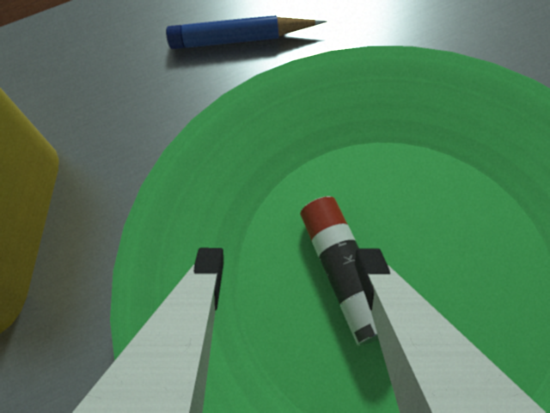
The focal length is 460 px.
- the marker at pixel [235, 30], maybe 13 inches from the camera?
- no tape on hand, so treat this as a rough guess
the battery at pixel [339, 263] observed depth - 7.8 inches
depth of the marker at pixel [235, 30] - 10.9 inches
